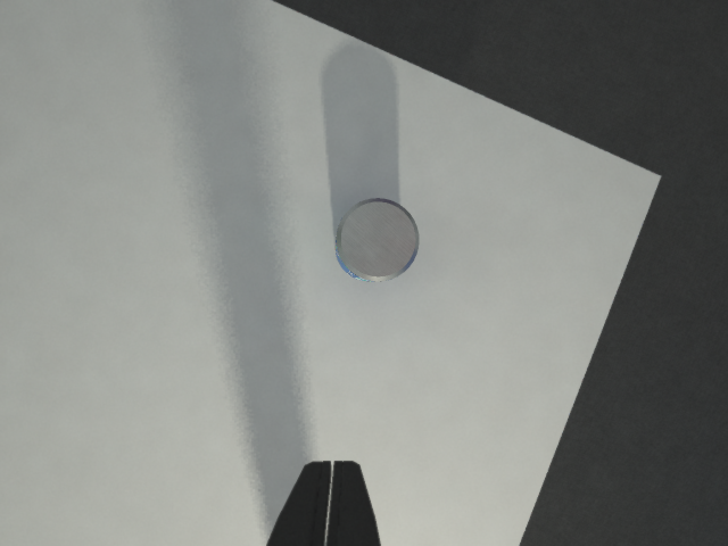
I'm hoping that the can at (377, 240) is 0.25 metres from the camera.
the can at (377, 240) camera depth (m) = 0.39
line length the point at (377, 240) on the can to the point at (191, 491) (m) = 0.343
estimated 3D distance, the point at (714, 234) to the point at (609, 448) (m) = 0.753
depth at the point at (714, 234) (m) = 1.408
